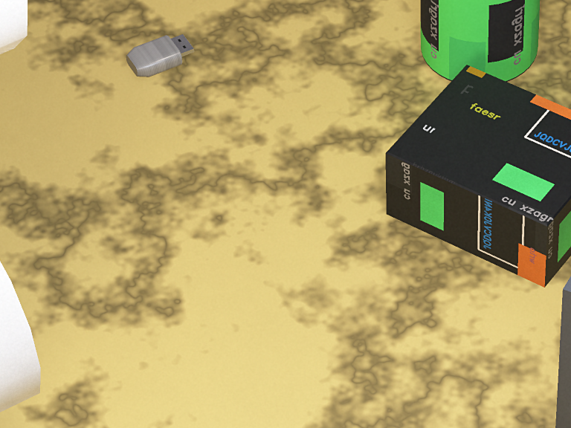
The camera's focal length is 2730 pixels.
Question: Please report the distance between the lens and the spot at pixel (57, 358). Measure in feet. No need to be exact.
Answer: 5

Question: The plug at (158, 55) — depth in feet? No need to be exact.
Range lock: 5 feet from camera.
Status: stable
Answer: 5

